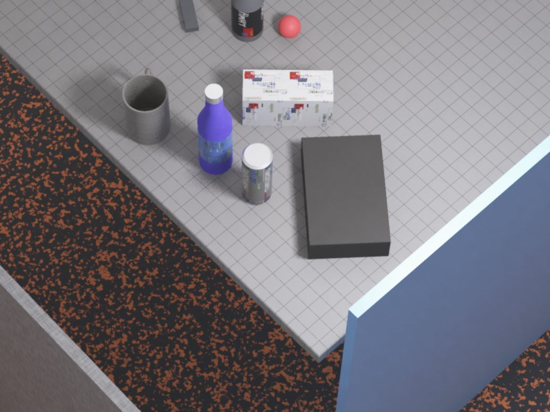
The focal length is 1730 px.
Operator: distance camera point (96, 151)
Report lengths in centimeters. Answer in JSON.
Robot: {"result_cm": 396}
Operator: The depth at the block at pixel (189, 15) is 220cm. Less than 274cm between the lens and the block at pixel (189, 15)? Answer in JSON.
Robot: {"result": true}
